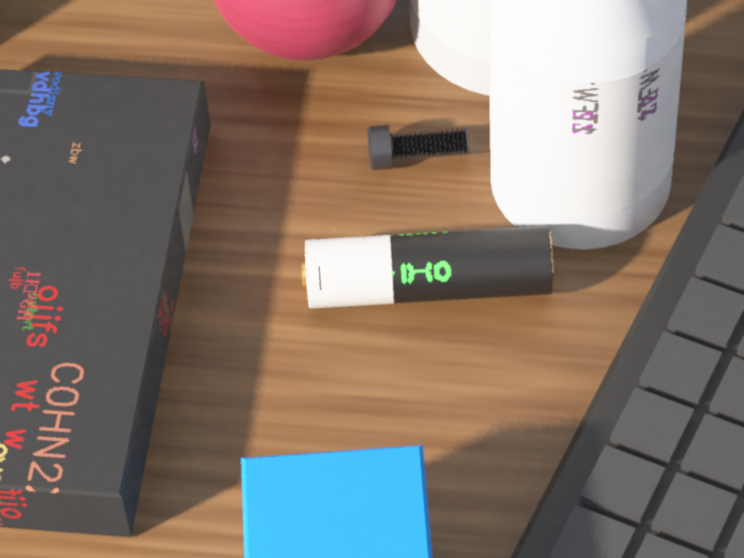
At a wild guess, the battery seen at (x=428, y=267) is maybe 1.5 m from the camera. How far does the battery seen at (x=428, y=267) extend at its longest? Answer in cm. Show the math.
Depth ≈ 66.8 cm
Endpoints: (301, 274), (551, 260)
Apparent size = sqrt((551 - 301)^2 + (274 - 260)^2) = 250 px
Focal length ≈ 2540 px
True size = depth * apparent size / focal length = 66.8 * 250 / 2540 = 6.6 cm
